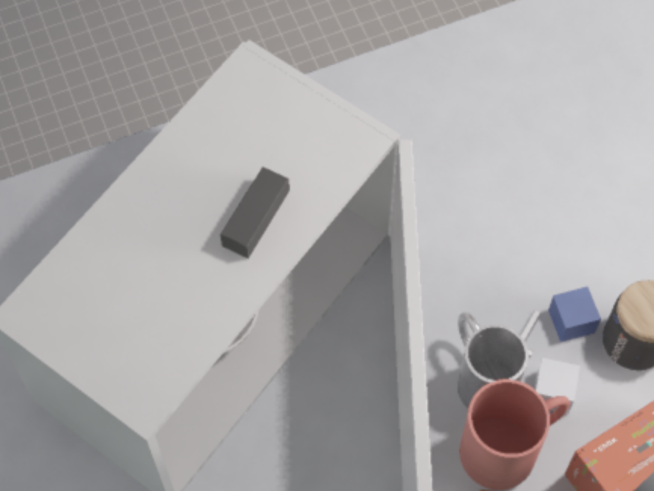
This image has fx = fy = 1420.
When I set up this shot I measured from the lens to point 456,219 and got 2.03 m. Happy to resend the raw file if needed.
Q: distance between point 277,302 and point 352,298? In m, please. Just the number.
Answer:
0.11
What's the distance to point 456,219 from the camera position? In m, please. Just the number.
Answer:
2.03
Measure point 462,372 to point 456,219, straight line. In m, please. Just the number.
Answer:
0.27
